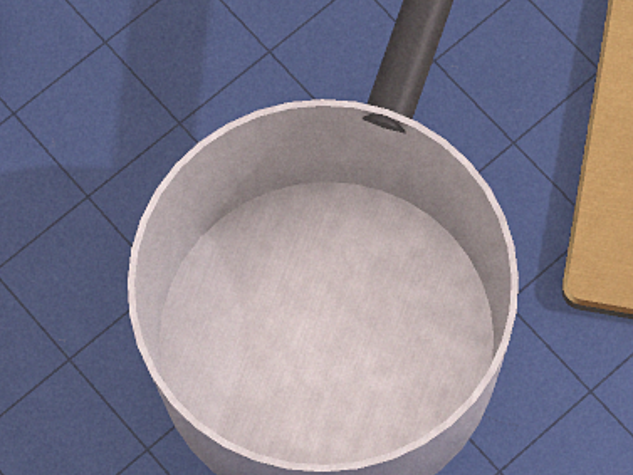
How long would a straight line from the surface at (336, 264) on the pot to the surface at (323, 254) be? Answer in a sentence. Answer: Between the surface at (336, 264) on the pot and the surface at (323, 254), the distance is 0.3 inches.
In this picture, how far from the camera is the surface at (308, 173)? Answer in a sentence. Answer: The distance between the lens and the surface at (308, 173) is 41 inches.
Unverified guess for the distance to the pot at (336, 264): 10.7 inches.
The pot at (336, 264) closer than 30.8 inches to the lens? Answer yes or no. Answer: No
